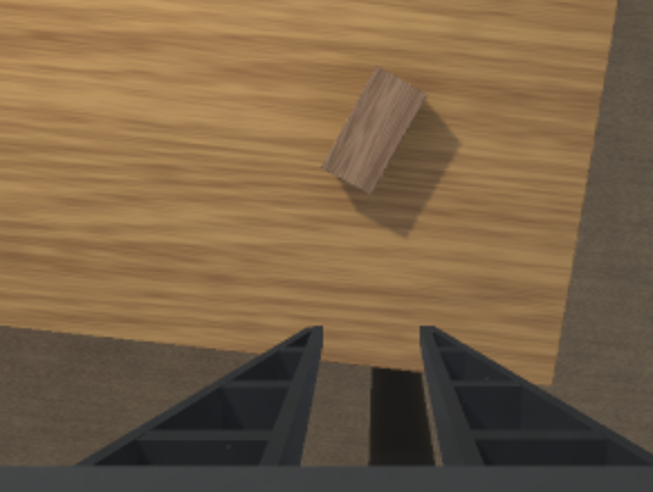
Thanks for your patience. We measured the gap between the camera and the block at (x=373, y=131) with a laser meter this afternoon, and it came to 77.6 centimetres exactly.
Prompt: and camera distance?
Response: 77.6 centimetres

